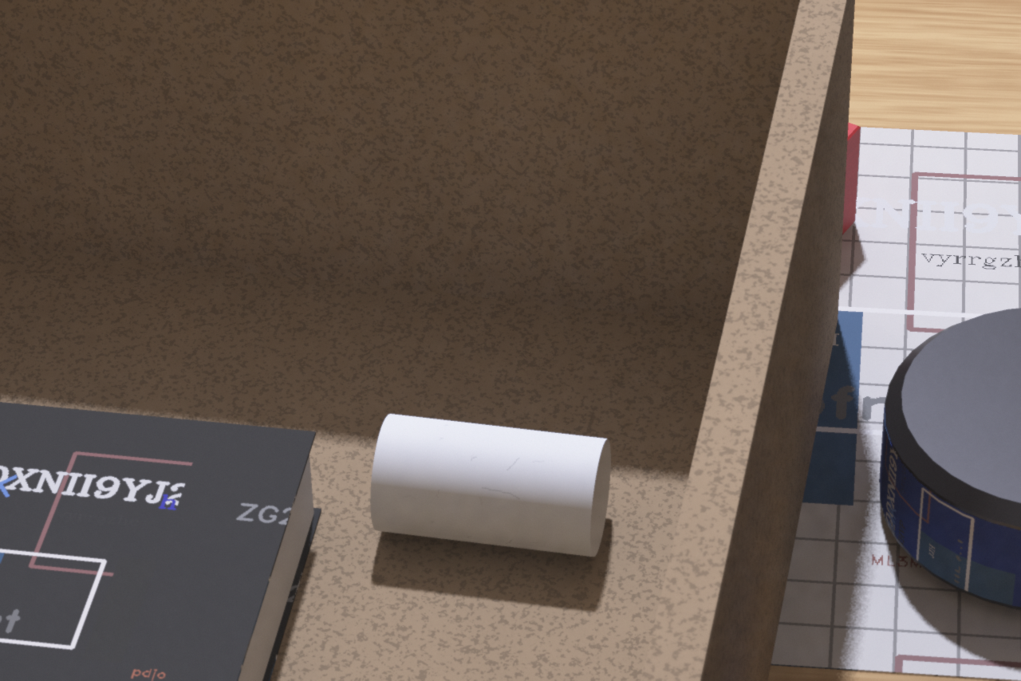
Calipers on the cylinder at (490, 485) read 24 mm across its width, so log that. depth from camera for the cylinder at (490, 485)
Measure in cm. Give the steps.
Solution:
True size: about 2.4 cm (given)
Endpoints: (483, 543), (497, 426)
Size in pixels = sqrt((497 - 483)^2 + (543 - 426)^2) = 118 px
Focal length: about 3370 px
Depth = focal length * true size / size in pixels = 3370 * 2.4 / 118 = 68.5 cm
